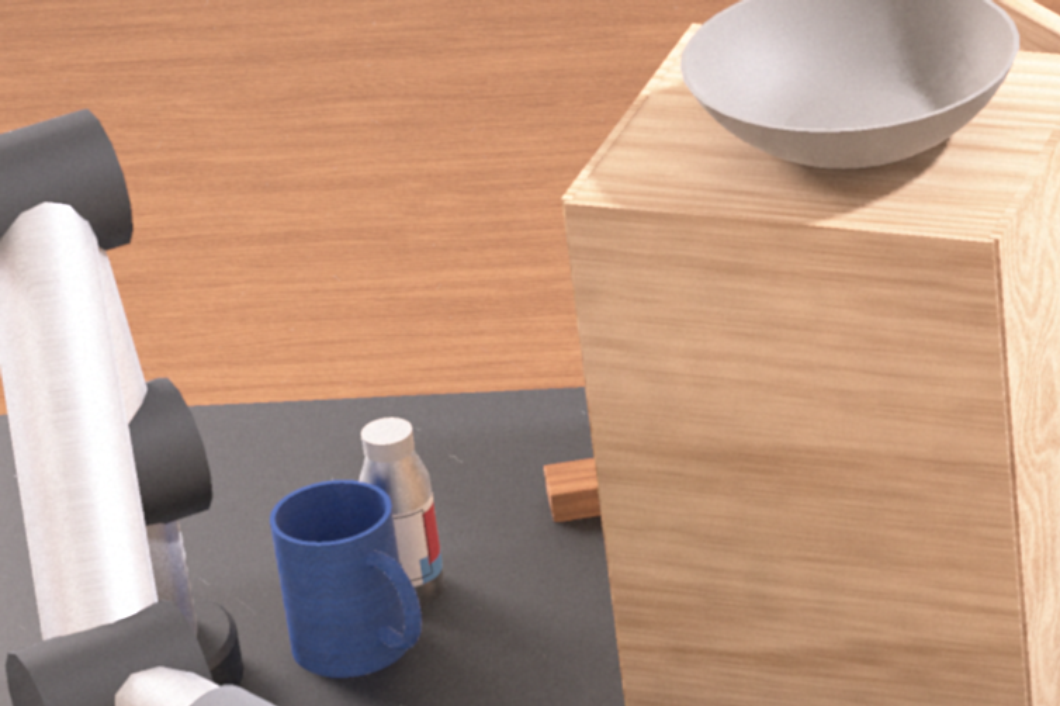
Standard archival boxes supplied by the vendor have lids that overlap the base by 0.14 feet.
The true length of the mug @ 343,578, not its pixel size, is 0.4 feet.
